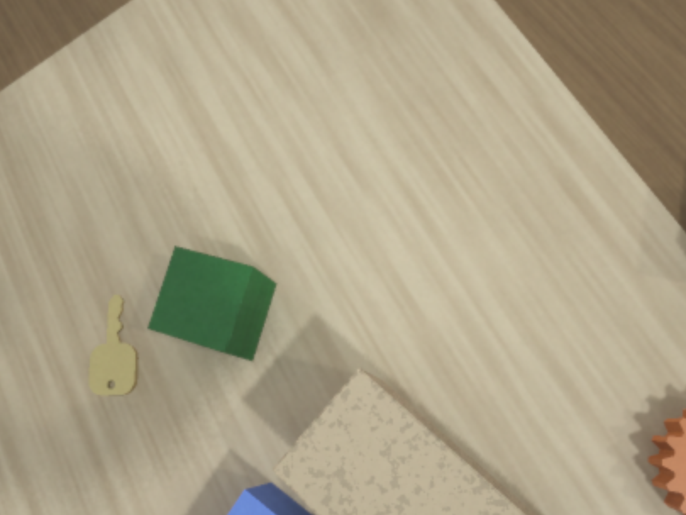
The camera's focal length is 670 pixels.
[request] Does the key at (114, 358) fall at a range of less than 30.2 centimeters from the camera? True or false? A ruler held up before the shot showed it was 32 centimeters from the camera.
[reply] False
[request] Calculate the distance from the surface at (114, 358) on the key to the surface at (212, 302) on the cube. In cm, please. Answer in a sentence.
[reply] It comes to 7.6 centimeters.
